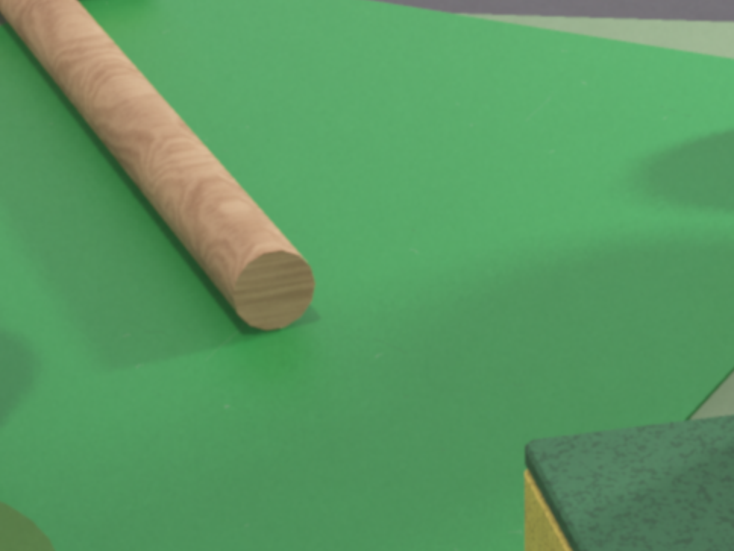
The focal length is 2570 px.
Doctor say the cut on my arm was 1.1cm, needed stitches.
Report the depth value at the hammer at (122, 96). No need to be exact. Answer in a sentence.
The distance between the lens and the hammer at (122, 96) is 86cm.
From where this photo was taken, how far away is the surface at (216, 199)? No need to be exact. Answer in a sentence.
The camera sees the surface at (216, 199) at a depth of 77cm.
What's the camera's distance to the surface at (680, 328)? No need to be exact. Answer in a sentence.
Measured from the camera, the surface at (680, 328) is 74cm away.
